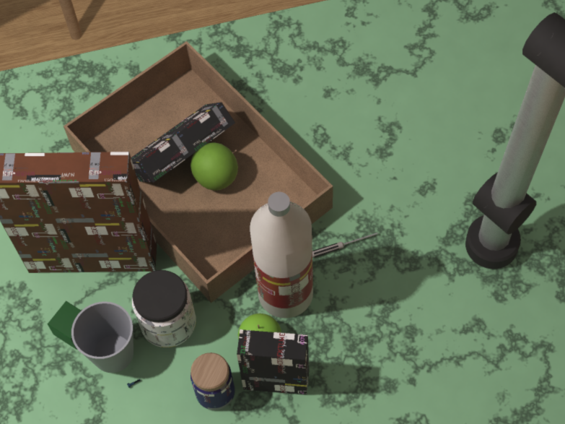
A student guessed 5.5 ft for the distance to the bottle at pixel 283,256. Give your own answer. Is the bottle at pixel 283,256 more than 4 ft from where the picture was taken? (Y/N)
Y.
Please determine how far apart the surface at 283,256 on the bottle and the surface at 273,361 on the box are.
About 0.5 ft.
